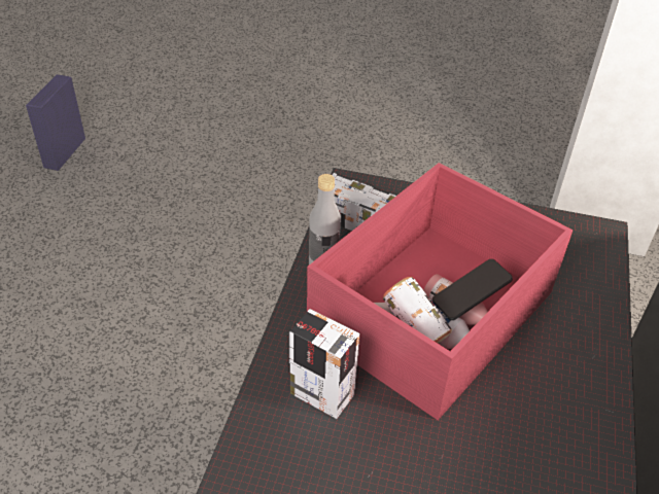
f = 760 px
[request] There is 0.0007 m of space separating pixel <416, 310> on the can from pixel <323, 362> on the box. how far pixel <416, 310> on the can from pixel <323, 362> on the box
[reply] I think there's been a mix-up: it looks like 0.2 m, not 0.0007 m.
